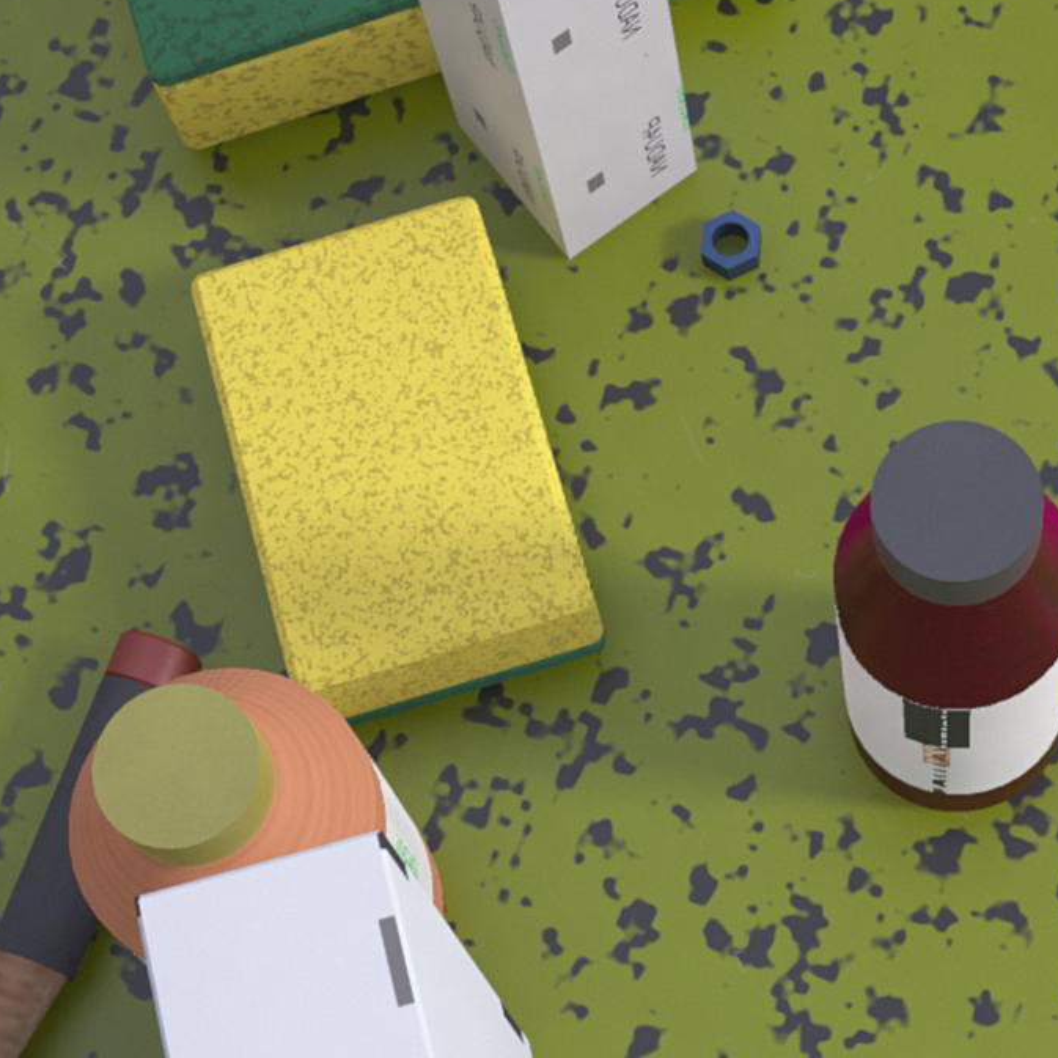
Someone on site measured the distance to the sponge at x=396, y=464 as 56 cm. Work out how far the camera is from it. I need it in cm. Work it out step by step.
Depth ≈ 56.0 cm (given)
So the depth is 56.0 cm.
